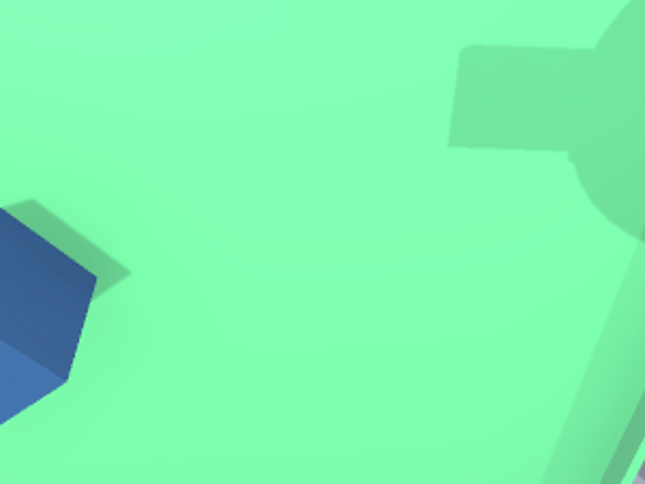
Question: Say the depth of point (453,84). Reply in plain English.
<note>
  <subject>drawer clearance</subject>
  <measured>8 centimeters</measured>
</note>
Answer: About 18 centimeters from the camera.

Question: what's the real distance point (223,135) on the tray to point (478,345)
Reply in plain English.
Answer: I'd say 8.5 centimeters.

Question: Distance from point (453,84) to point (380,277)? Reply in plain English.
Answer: roughly 5.3 centimeters

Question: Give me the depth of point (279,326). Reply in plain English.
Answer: Somewhere near 22.6 centimeters.

